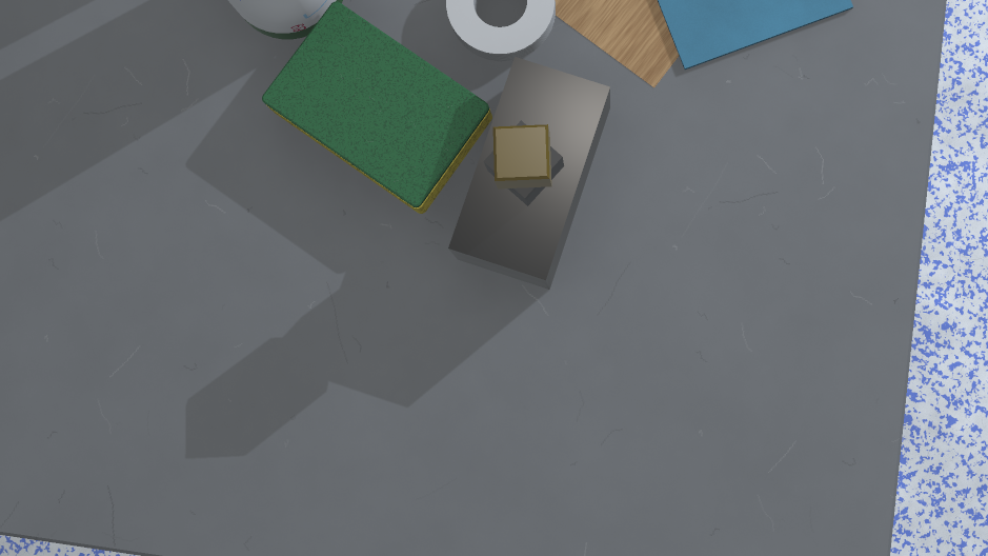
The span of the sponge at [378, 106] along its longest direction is 11.7 centimeters.
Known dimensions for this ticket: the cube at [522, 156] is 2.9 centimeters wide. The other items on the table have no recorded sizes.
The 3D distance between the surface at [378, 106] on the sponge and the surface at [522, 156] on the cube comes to 12.9 centimeters.
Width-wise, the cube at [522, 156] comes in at 2.9 centimeters.
